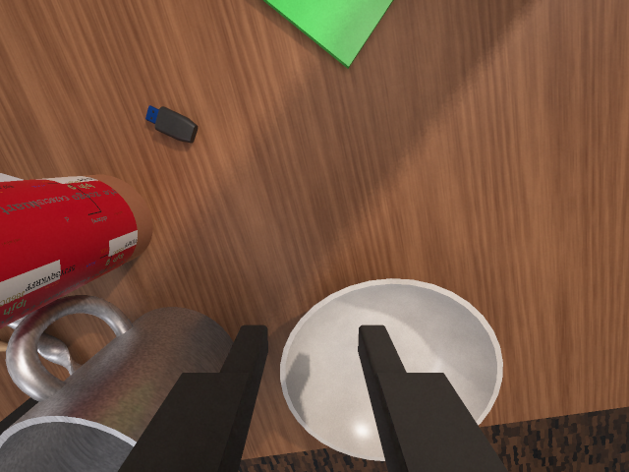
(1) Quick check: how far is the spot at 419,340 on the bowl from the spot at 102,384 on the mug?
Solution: 0.174 m.
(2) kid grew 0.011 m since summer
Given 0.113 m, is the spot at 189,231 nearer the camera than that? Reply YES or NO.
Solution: NO.
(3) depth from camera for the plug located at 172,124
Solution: 0.154 m.
